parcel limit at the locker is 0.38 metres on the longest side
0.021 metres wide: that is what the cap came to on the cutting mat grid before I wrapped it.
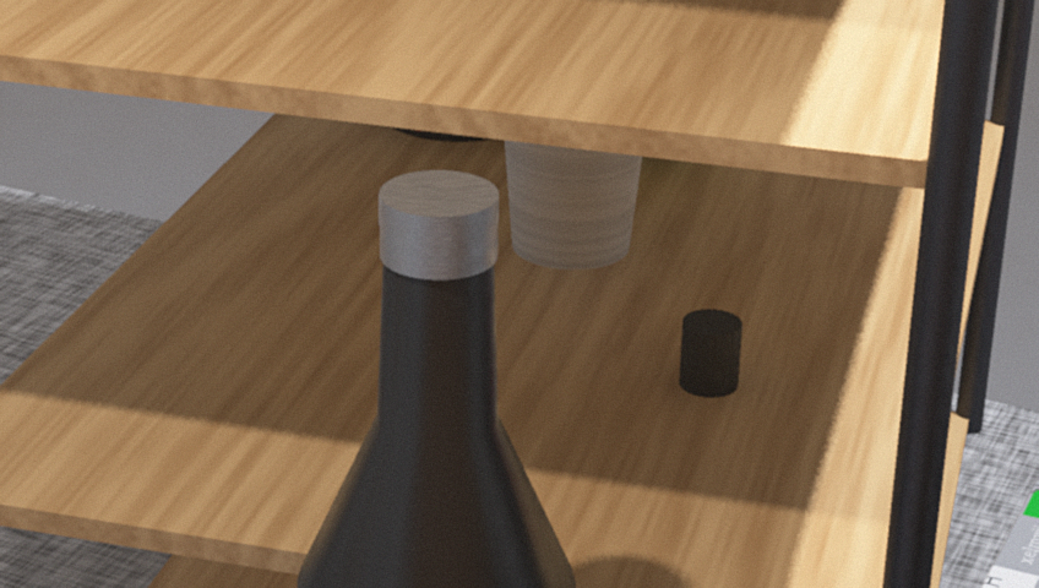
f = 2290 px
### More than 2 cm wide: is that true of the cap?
yes

